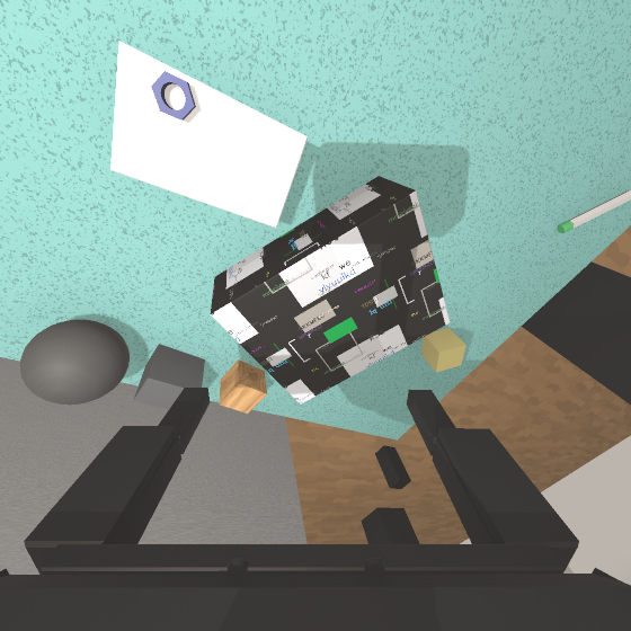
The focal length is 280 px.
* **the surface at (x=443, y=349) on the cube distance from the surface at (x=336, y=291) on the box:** 18.6 cm.
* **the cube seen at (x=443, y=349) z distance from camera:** 33 cm.
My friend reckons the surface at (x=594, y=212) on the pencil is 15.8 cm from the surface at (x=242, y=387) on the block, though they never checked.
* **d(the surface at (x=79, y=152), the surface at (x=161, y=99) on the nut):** 9.4 cm.
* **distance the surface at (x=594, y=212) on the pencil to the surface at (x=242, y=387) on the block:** 40.8 cm.
